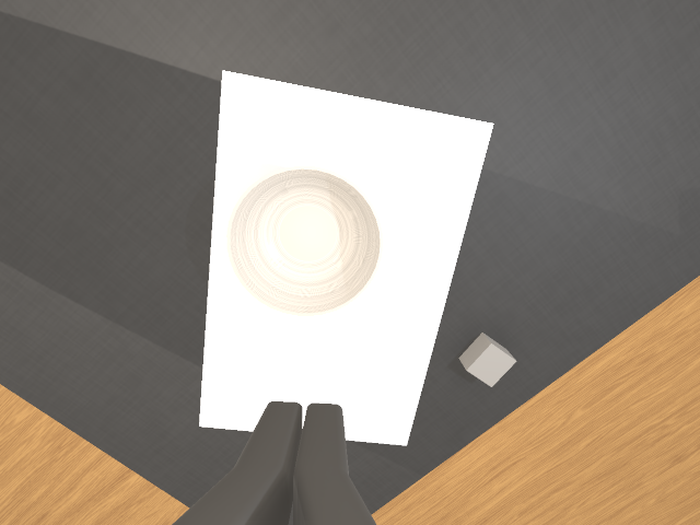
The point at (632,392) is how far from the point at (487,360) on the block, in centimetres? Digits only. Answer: 155.7
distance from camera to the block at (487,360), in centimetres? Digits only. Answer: 43.4
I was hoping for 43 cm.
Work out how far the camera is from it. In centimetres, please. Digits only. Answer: 43.4
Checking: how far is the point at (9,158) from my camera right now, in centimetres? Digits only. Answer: 36.1
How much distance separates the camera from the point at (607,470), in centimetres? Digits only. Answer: 167.8
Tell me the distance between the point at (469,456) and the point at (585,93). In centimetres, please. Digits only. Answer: 160.1
